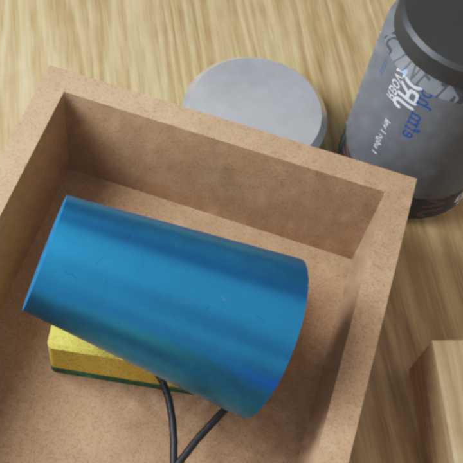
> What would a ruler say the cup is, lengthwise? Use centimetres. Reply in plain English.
About 11 cm, I think.
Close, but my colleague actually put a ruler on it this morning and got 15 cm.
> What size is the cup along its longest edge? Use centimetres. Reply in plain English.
That's given as 15 cm.
